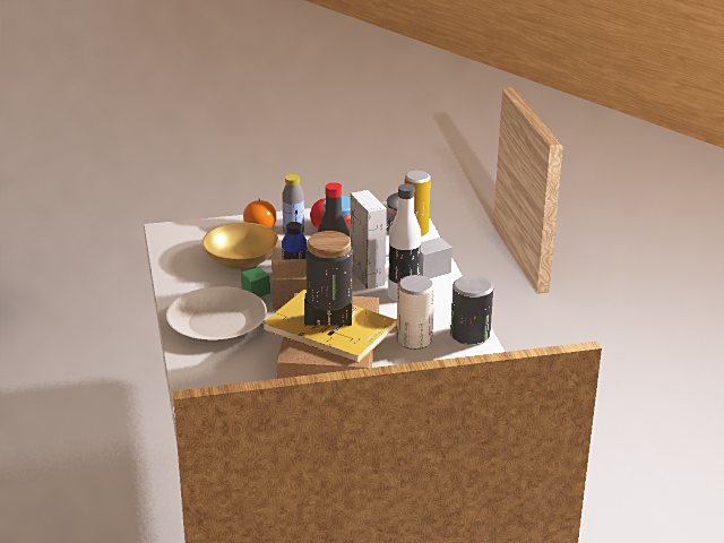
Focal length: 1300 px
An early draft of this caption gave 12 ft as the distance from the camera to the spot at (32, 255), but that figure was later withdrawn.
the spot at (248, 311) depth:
8 ft
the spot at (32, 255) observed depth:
14 ft
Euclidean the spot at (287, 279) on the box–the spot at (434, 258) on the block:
1 ft
